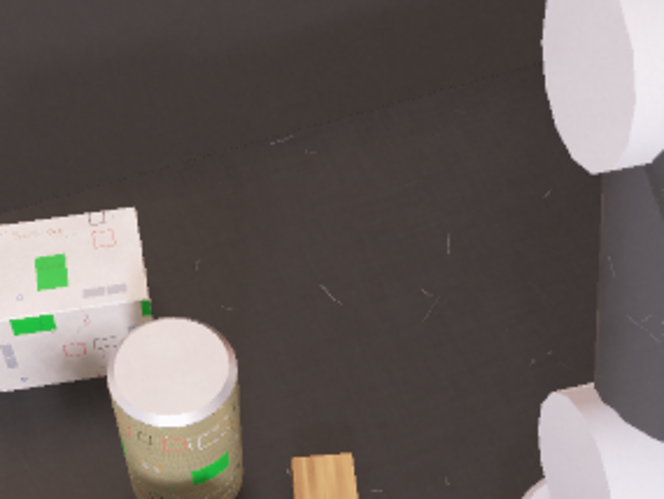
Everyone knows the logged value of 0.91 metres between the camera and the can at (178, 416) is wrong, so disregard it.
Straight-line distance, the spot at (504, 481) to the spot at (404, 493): 0.06 metres.
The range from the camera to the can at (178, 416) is 0.56 metres.
